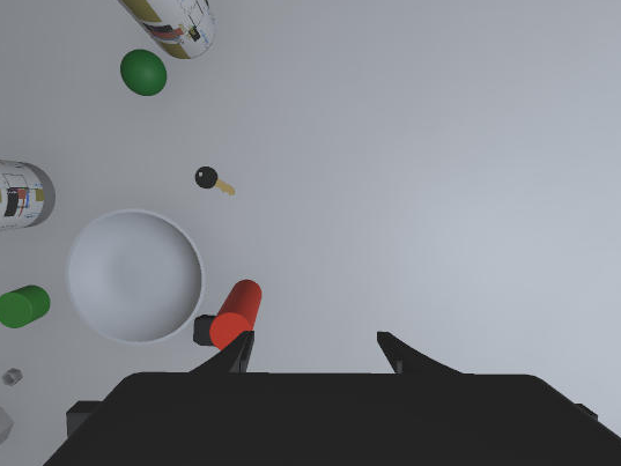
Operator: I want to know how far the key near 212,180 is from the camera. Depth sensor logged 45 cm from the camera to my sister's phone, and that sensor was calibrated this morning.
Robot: 30.2 cm.
